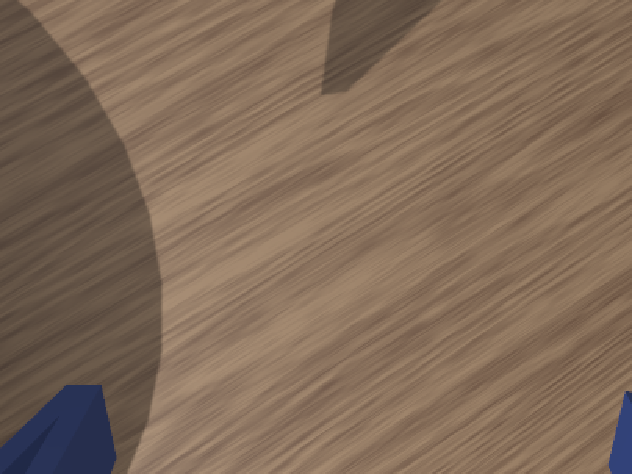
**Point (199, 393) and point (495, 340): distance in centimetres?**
Roughly 6.9 centimetres

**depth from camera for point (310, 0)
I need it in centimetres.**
Roughly 15 centimetres

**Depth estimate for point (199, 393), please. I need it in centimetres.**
Roughly 15.5 centimetres

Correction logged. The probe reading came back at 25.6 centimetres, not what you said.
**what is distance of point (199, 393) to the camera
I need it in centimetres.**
25.6 centimetres

